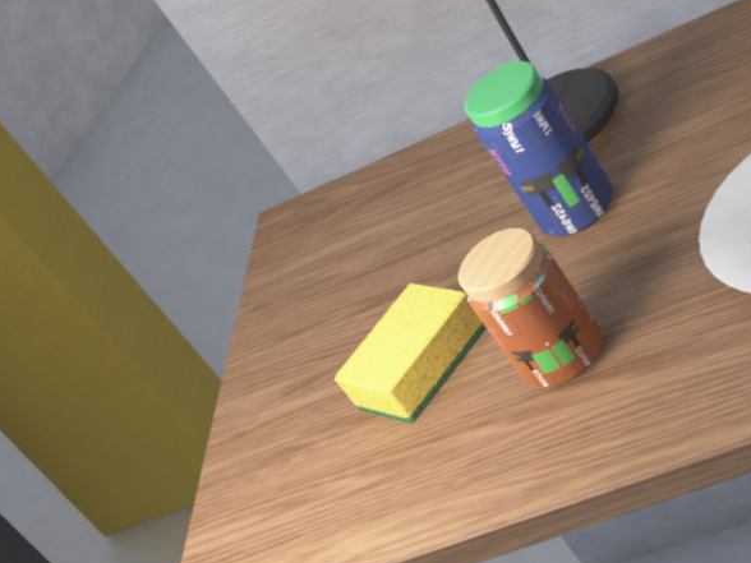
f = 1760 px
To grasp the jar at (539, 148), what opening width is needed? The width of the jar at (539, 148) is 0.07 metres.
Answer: 0.07 metres, as you mentioned.
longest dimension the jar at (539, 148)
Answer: 0.15 metres.
